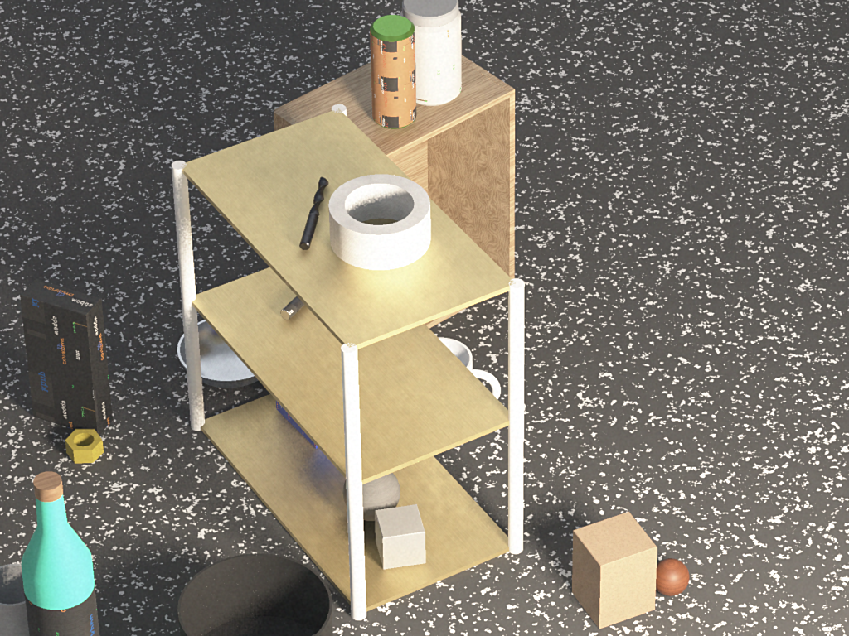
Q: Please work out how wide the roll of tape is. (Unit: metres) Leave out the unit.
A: 0.11
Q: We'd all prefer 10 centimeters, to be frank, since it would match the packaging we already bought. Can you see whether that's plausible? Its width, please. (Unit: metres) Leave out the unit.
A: 0.11
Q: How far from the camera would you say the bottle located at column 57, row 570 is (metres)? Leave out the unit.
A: 3.66
